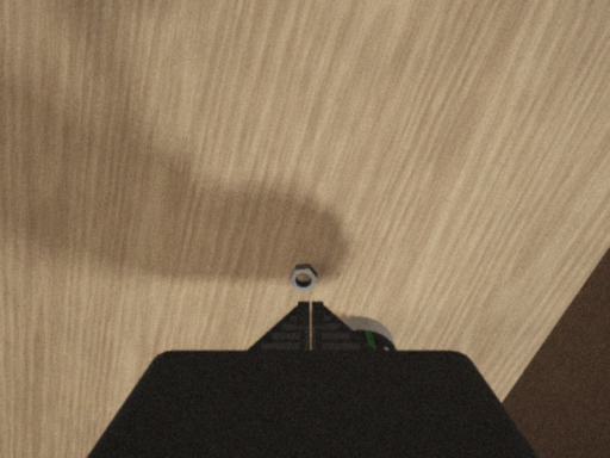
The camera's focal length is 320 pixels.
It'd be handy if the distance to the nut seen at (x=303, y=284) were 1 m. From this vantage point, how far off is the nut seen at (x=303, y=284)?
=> 0.216 m
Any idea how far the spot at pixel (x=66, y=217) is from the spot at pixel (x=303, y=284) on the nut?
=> 0.162 m
